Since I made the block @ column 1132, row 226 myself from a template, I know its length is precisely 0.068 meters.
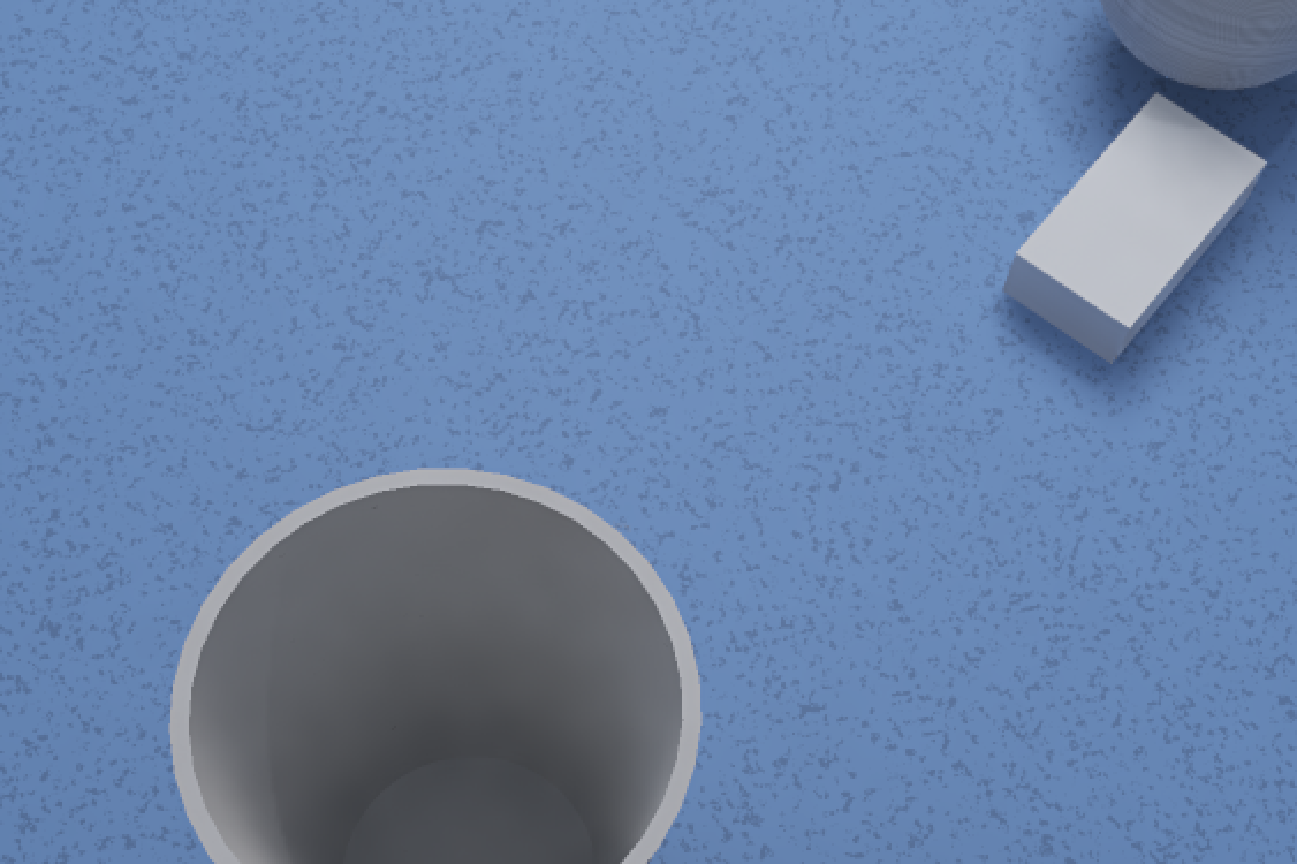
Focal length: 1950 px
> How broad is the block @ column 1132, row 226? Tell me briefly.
0.036 meters
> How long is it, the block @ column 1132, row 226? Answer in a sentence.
That's given as 0.068 meters.
